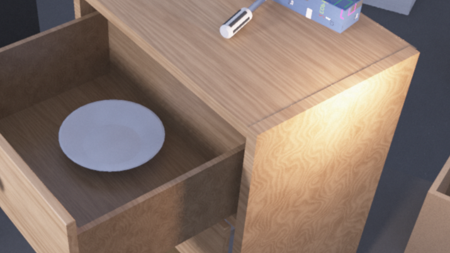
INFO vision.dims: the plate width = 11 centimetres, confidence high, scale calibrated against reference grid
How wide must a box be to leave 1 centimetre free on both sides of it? 13 centimetres
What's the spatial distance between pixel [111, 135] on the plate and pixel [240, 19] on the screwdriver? About 18.2 centimetres
